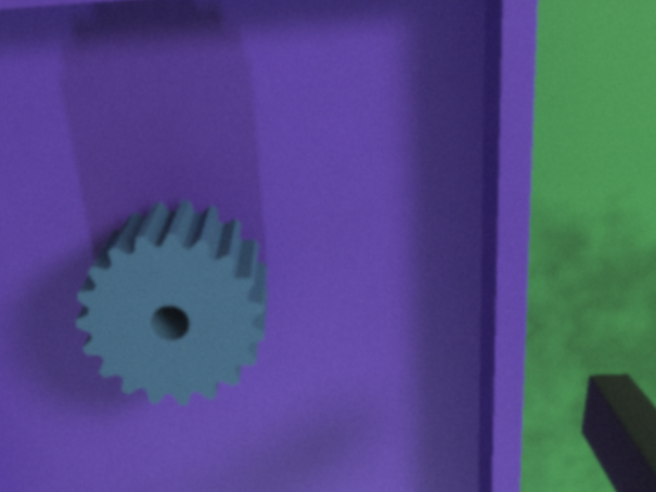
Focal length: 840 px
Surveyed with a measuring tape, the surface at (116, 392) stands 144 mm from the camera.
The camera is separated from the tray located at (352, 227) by 135 mm.
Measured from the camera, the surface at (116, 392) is 144 mm away.
